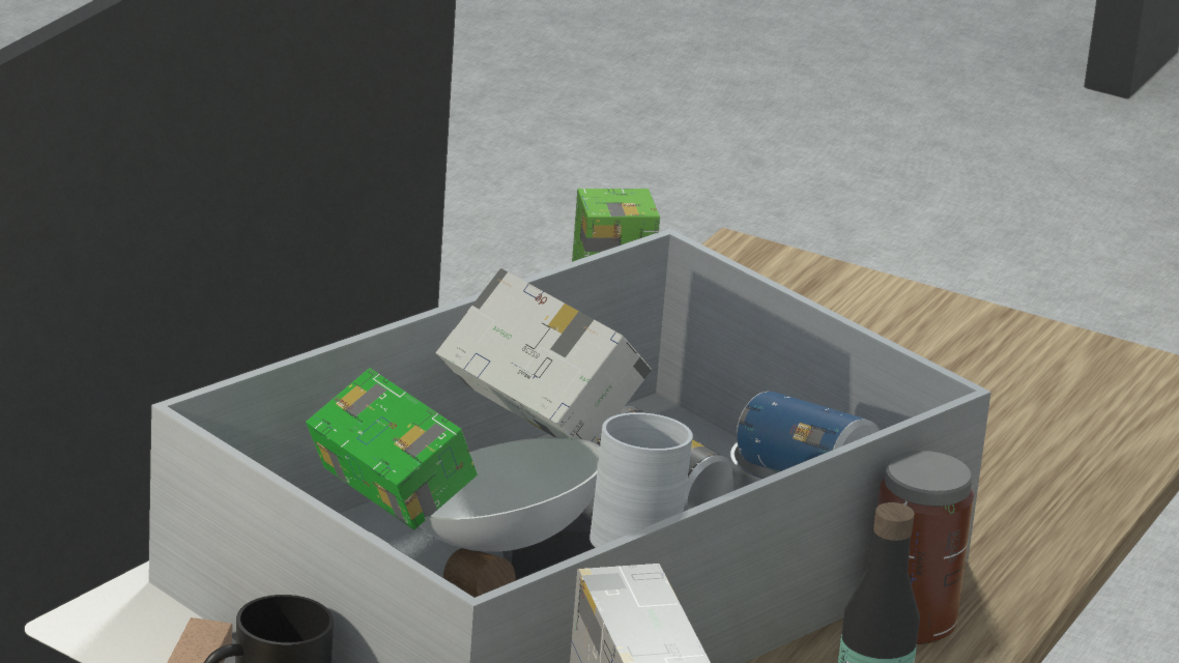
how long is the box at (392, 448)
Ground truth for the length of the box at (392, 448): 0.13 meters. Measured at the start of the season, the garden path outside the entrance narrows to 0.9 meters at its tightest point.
0.13 meters.
